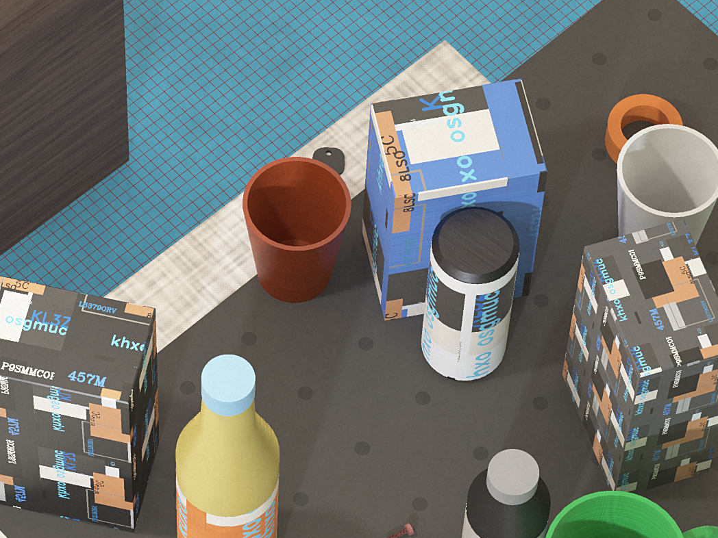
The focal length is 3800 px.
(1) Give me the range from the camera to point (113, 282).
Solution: about 3.1 m
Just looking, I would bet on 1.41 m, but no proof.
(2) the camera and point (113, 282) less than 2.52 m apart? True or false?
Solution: false
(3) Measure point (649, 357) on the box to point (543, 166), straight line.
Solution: about 0.15 m
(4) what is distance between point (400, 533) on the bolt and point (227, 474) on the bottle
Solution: about 0.19 m
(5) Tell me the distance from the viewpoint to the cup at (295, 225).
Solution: about 2.41 m
